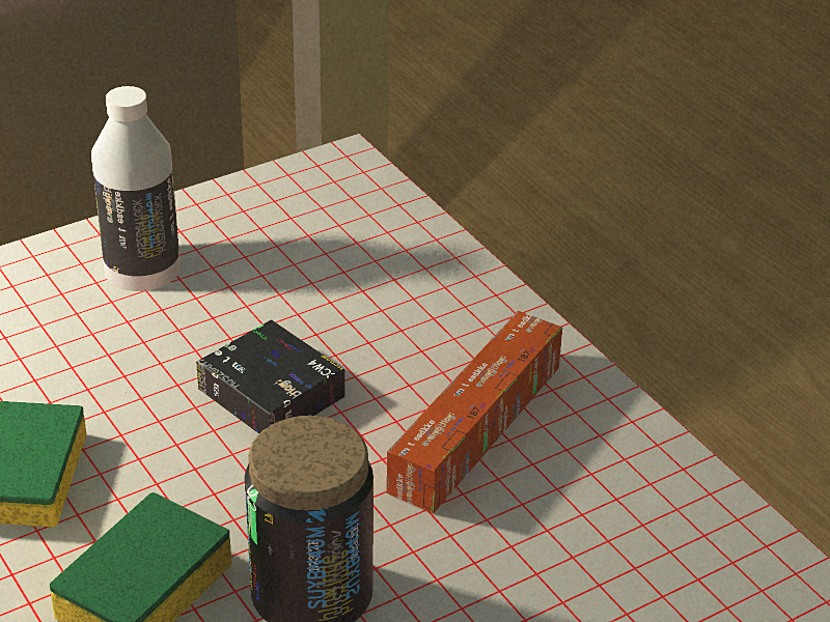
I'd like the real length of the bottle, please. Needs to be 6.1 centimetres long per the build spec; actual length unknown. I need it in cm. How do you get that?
Distance ≈ 135.8 cm
Opposite edges: (125, 86), (143, 290)
Size in pixels = sqrt((143 - 125)^2 + (290 - 86)^2) = 205 px
Focal length ≈ 1760 px
Actual size = distance * size in pixels / focal length = 135.8 * 205 / 1760 = 15.8 cm
